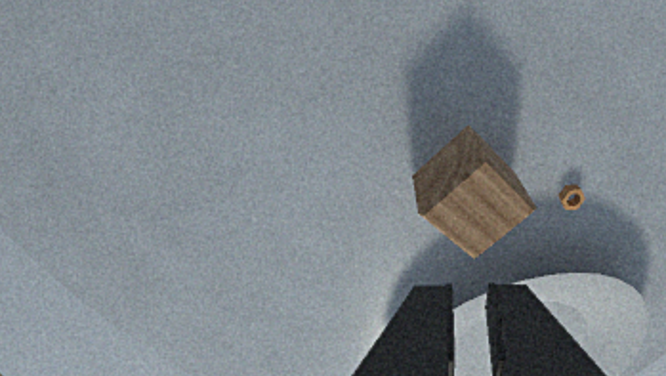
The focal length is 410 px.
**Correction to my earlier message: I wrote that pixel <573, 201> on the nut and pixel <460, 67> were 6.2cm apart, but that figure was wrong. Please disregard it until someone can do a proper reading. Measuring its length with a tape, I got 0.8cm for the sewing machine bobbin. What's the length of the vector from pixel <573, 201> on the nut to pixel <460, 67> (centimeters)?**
7.7cm

